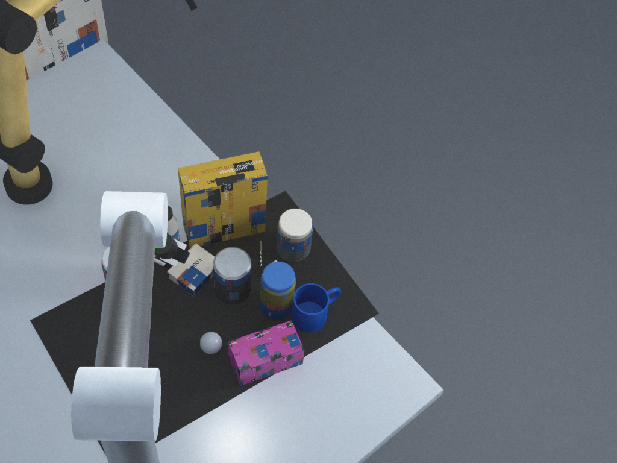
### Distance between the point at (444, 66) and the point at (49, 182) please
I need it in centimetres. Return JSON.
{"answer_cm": 154.4}

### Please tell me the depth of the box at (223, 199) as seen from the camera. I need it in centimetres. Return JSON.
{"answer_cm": 187.4}

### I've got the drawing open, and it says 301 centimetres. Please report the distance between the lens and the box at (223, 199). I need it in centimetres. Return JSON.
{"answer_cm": 301}

